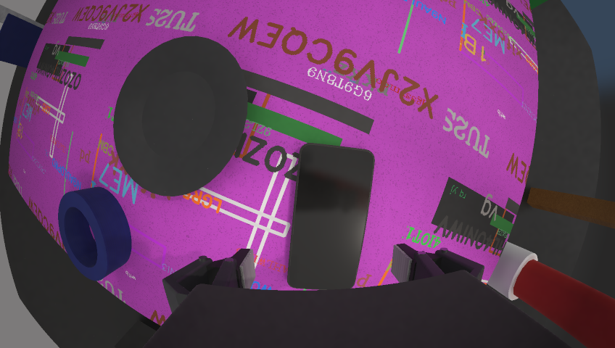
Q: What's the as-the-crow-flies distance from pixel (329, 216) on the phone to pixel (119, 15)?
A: About 40cm.
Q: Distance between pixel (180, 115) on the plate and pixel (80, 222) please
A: About 22cm.
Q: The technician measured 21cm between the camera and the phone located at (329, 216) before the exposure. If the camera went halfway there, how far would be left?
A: 10.5cm.
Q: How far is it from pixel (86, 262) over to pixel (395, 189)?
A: About 39.4cm.
